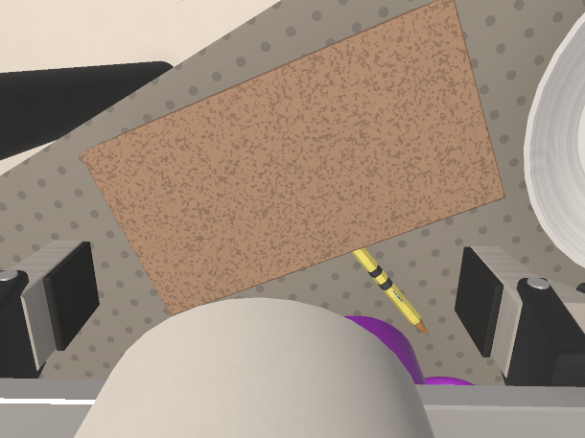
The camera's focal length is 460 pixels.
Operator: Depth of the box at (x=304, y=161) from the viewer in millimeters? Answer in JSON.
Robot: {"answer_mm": 188}
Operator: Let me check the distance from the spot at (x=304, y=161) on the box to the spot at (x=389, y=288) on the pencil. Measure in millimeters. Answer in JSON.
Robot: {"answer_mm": 123}
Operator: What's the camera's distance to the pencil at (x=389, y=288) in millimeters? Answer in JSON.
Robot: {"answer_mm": 276}
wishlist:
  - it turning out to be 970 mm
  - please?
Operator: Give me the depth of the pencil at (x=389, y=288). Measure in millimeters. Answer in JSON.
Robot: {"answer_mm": 276}
